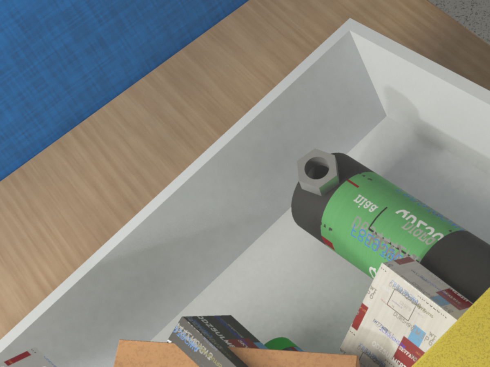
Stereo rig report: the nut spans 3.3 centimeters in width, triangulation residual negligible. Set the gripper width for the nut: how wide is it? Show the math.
Physical size = 3.3 cm (as stated)
There's nothing to calculate: the width is 3.3 cm.
